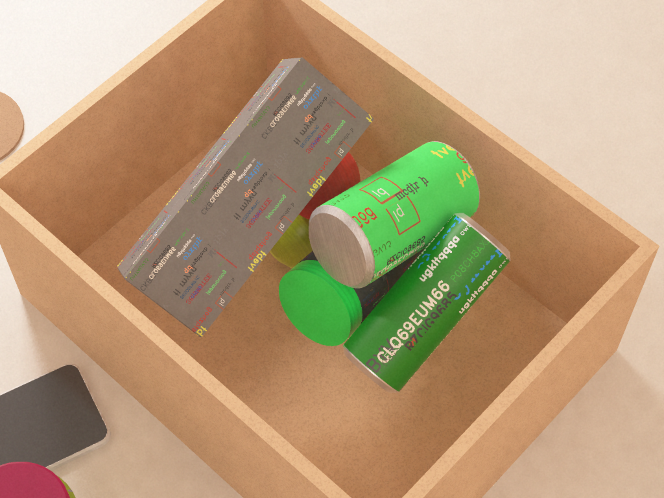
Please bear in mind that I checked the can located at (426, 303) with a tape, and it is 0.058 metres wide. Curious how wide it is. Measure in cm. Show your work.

True span ≈ 5.8 cm (given)
There's nothing to calculate: the width is 5.8 cm.
